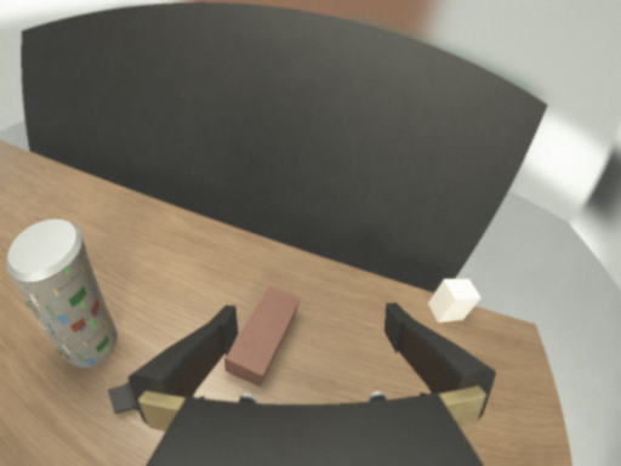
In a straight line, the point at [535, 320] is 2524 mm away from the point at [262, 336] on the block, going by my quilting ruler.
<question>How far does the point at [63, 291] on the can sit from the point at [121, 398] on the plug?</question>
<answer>It comes to 115 mm.</answer>
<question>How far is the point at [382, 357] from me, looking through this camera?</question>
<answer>Depth: 322 mm.</answer>
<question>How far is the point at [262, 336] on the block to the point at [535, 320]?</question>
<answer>It comes to 2524 mm.</answer>
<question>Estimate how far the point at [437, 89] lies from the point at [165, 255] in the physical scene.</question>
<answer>686 mm</answer>
